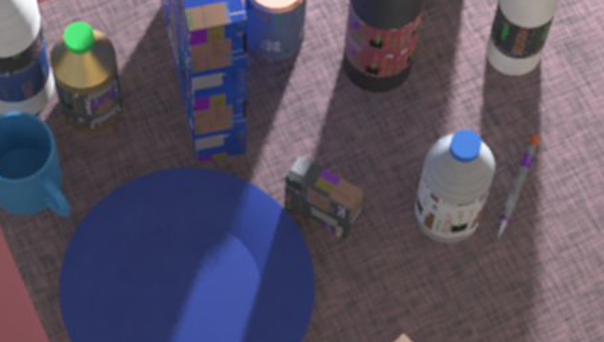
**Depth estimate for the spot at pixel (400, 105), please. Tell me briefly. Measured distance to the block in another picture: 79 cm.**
It's 204 cm away.

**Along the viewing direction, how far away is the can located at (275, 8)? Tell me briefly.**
That's 195 cm.

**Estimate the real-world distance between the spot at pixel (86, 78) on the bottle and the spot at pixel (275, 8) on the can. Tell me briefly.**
They're about 21 cm apart.

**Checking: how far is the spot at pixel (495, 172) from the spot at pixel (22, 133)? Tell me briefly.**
Looks like 50 cm.

